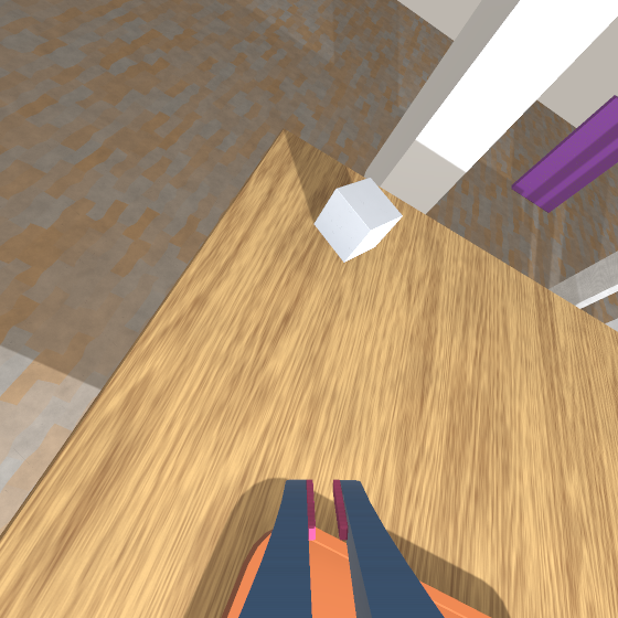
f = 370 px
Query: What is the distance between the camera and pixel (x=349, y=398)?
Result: 11.8 inches.
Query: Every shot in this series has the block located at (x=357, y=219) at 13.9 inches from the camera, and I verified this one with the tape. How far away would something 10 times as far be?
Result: 139 inches.
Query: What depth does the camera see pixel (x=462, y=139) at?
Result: 49.6 inches.
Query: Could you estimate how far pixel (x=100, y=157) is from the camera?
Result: 56.8 inches.
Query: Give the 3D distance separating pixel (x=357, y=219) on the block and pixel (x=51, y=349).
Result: 42.7 inches.
